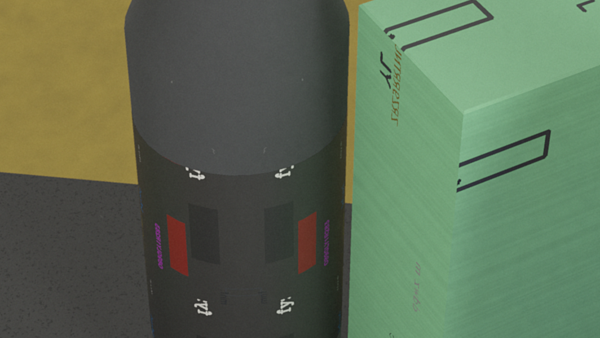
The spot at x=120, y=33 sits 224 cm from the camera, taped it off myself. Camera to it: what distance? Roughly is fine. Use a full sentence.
Measured from the camera, the spot at x=120, y=33 is 224 cm away.
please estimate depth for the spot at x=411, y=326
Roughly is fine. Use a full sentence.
The z-distance from the camera to the spot at x=411, y=326 is 51 cm.
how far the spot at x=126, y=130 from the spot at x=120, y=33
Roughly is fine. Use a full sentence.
The 3D distance between the spot at x=126, y=130 and the spot at x=120, y=33 comes to 21 cm.
